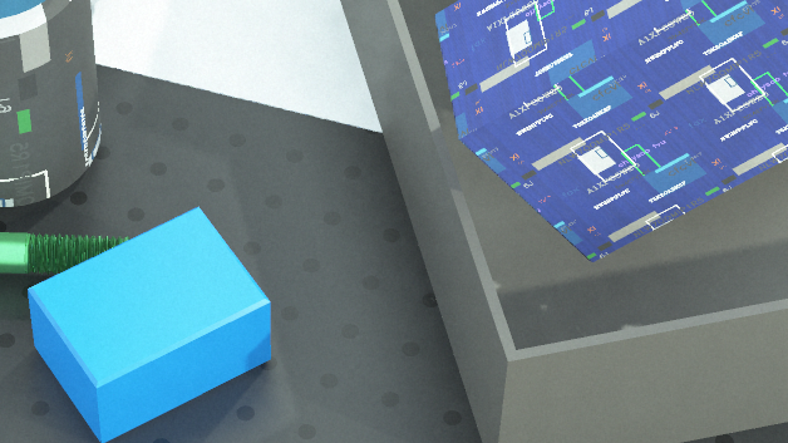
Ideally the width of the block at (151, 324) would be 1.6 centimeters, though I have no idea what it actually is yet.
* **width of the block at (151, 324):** 8.1 centimeters
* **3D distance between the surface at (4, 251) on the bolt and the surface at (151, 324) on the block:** 7.8 centimeters
